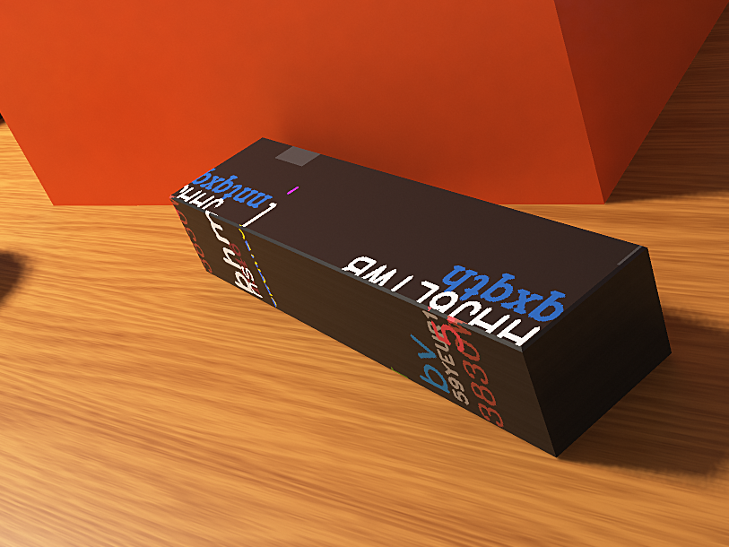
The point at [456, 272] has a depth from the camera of 27.7 centimetres.
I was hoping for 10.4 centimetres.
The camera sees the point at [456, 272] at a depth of 27.7 centimetres.
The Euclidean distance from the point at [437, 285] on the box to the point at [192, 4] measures 17.8 centimetres.
